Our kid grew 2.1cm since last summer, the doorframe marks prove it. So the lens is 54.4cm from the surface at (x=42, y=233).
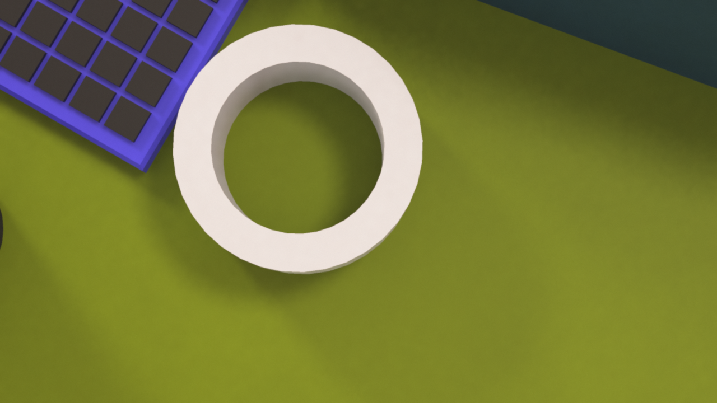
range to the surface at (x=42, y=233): 54.4cm.
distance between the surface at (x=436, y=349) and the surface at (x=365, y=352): 3.2cm.
